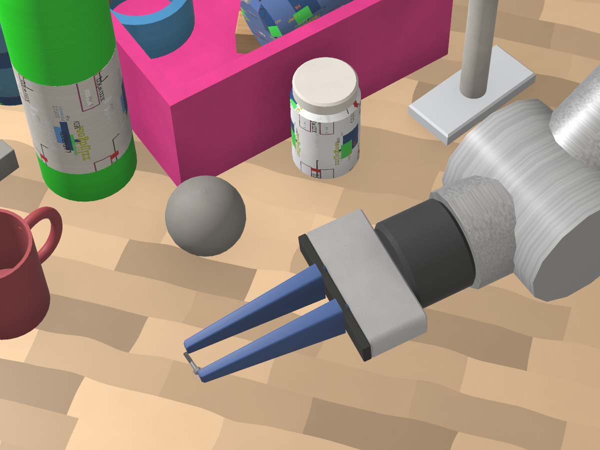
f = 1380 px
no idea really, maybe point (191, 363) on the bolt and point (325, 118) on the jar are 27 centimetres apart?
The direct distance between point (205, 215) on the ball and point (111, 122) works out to 11.8 centimetres.
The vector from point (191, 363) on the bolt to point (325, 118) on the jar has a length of 33.2 centimetres.
